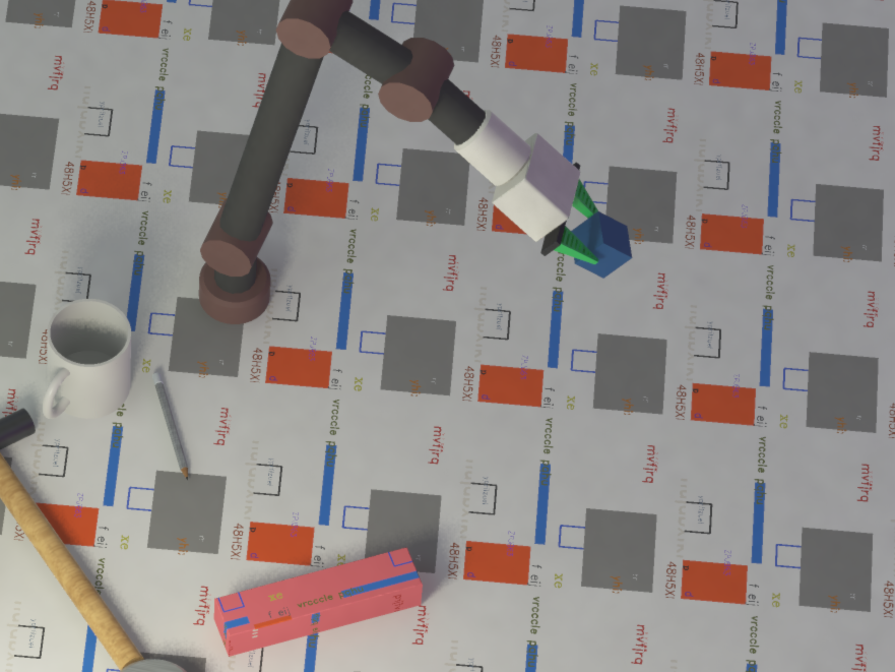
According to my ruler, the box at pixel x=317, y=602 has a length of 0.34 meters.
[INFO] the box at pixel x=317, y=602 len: 0.34 meters.
